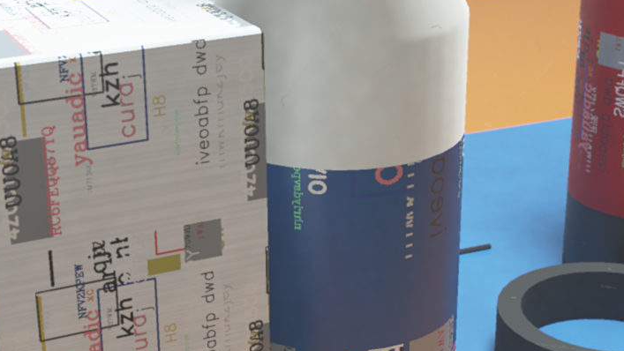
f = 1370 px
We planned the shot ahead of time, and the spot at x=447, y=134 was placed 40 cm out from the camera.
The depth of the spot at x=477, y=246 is 70.3 cm.
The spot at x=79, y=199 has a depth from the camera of 33.2 cm.
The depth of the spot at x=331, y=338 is 40.6 cm.
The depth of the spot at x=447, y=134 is 40 cm.
